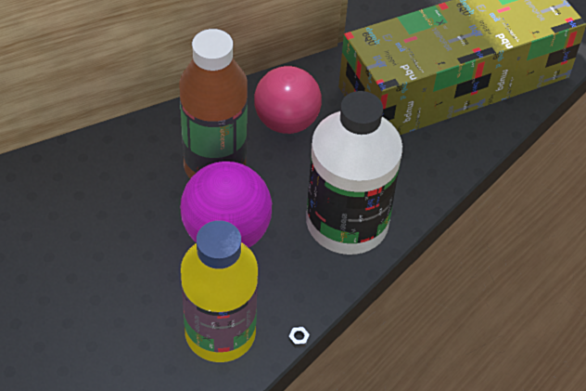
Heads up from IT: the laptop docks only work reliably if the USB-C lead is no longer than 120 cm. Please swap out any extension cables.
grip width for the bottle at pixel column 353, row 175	6.3 cm
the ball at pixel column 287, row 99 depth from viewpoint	94.2 cm
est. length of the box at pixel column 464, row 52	21.2 cm
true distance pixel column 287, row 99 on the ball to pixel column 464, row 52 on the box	15.2 cm
